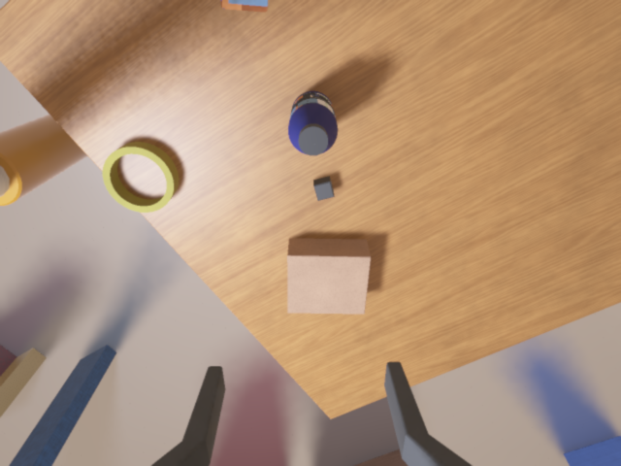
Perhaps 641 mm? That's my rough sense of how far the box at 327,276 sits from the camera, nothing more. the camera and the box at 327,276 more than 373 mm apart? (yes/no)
yes
